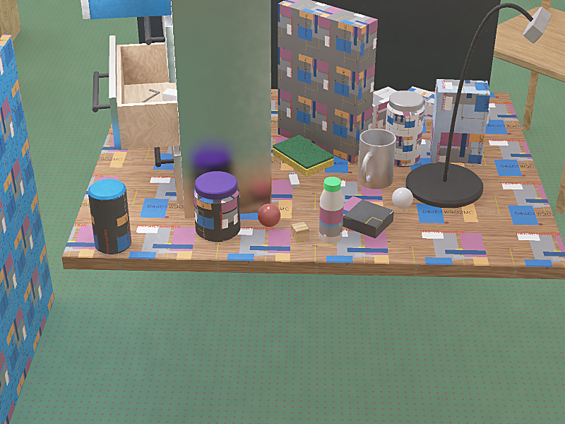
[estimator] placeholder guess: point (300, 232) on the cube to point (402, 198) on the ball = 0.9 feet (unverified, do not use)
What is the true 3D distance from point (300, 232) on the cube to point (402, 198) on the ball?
0.7 feet.
